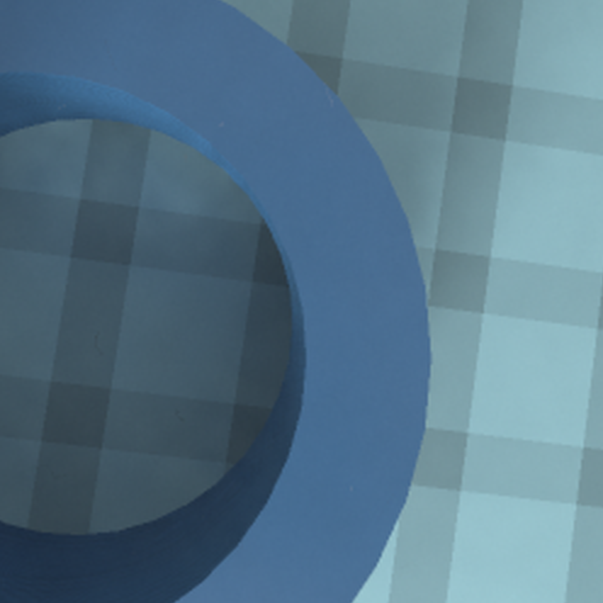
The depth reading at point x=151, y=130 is 16.6 centimetres.
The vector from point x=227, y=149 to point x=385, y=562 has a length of 9.2 centimetres.
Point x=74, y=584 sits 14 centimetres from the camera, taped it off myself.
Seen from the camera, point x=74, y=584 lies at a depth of 14 centimetres.
